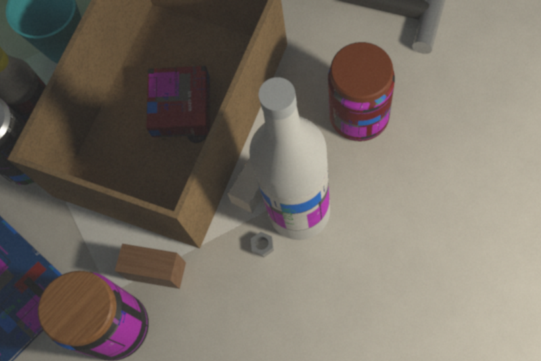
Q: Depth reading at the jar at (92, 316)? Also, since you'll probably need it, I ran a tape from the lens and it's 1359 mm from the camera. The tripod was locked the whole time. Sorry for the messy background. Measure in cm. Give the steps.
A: Distance from the camera = 135.9 cm (as stated)
There's nothing to calculate: the depth is 135.9 cm.
